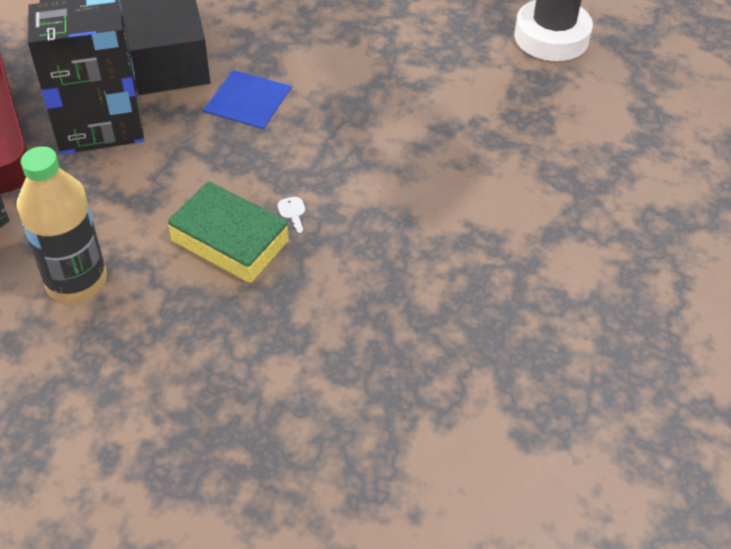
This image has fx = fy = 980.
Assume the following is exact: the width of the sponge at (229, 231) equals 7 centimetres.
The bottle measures 6 centimetres across.
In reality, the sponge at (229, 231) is 7 centimetres wide.
